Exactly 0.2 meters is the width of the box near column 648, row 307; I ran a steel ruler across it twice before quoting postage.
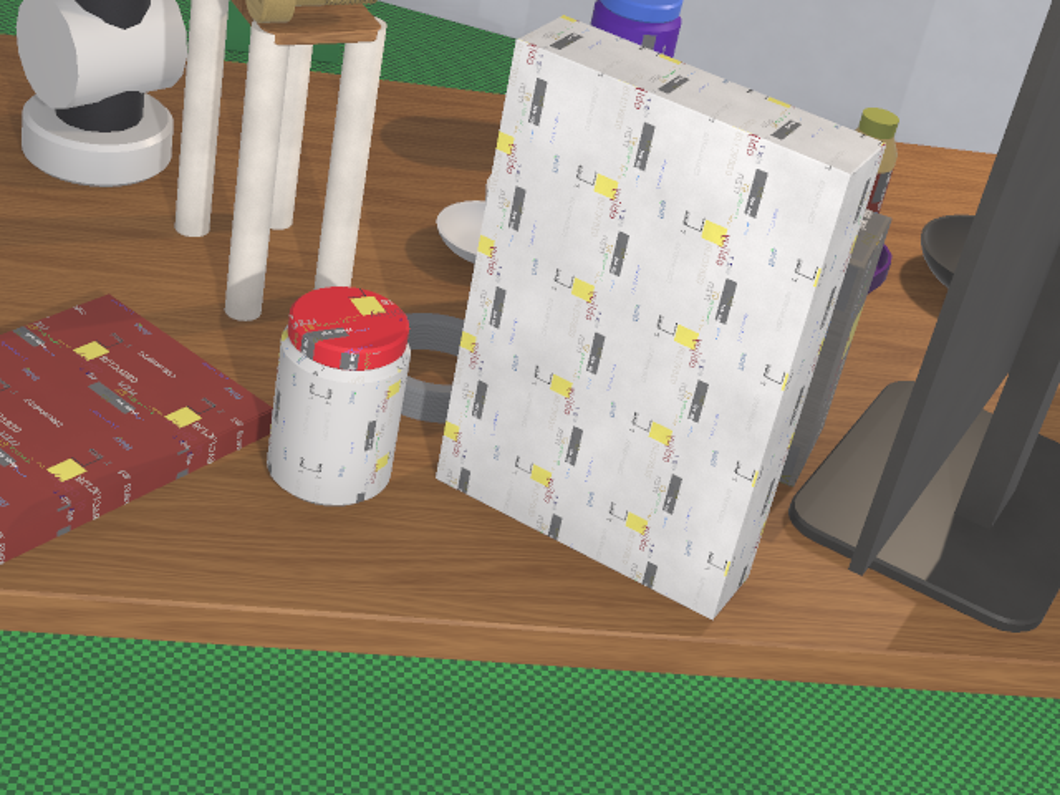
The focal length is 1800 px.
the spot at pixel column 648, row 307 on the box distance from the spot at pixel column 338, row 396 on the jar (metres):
0.19
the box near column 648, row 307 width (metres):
0.2
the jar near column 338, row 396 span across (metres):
0.07
